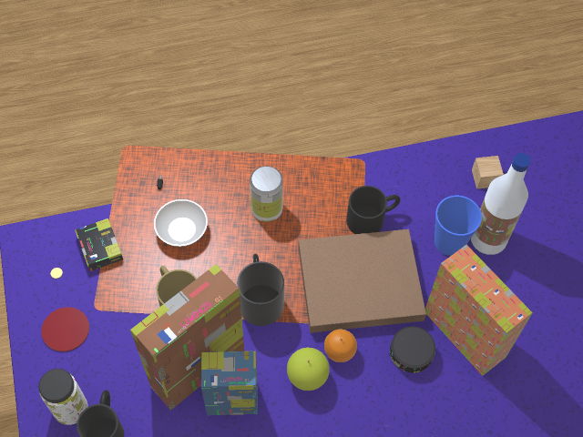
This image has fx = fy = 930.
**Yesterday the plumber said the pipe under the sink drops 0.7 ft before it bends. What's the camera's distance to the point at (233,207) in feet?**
6.4

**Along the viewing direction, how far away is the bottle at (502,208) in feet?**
5.8

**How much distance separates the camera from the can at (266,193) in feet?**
6

